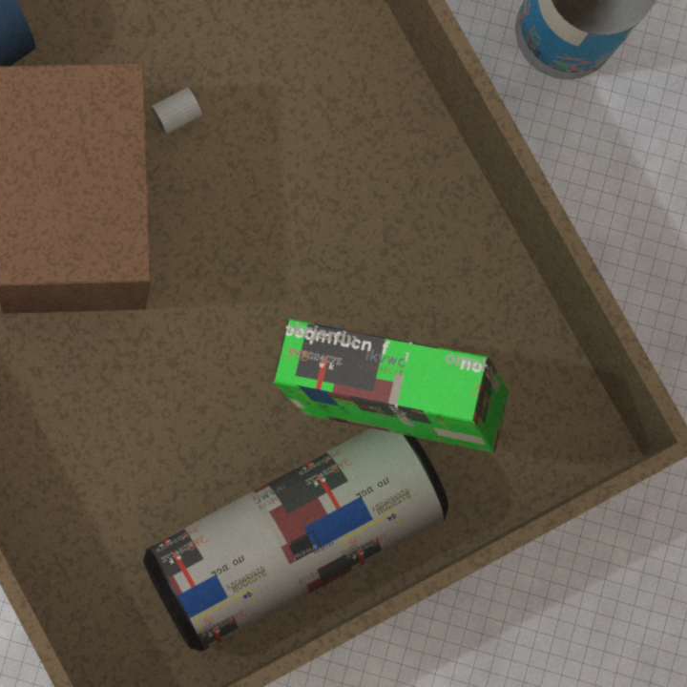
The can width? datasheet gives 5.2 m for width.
I think there's been a mix-up: it looks like 5.2 centimeters, not 5.2 m.
